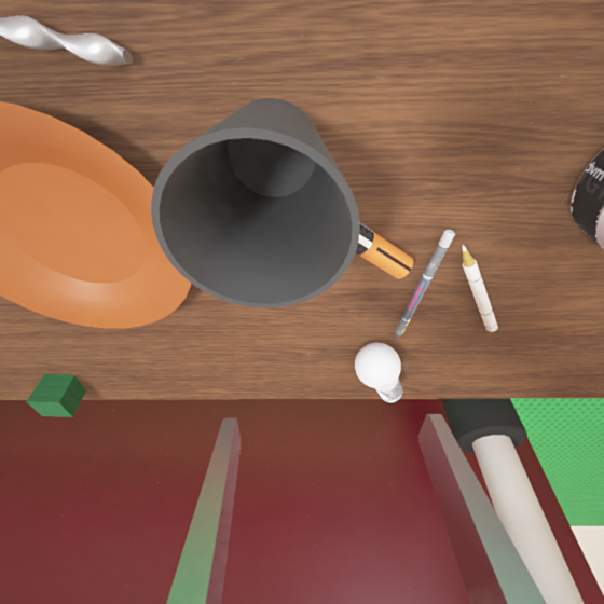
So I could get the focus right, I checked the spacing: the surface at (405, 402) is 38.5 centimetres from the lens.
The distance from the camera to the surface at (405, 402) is 38.5 centimetres.
